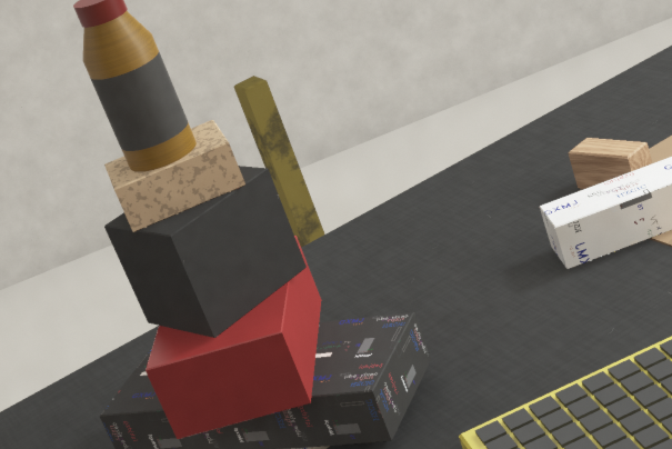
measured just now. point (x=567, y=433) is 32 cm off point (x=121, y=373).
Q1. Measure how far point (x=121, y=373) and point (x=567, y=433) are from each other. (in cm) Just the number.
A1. 32

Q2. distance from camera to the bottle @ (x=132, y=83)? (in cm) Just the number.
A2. 65.4

